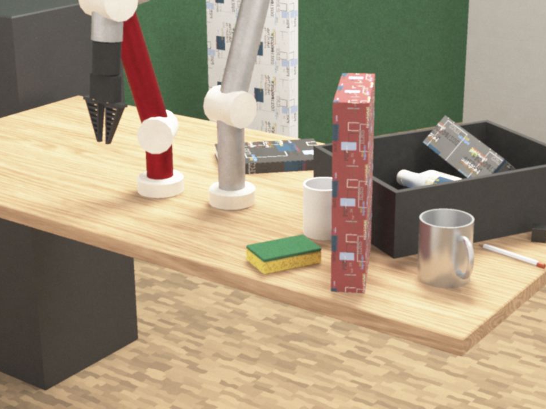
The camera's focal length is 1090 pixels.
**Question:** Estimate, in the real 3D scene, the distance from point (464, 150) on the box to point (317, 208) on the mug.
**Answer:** 0.33 meters

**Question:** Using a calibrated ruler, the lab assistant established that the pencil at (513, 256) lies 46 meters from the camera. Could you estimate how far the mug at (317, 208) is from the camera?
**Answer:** 1.93 meters

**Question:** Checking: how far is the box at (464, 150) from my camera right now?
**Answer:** 2.06 meters

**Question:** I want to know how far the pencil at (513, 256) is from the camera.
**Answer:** That 46 meters doesn't fit this picture. I'd estimate 1.86 meters.

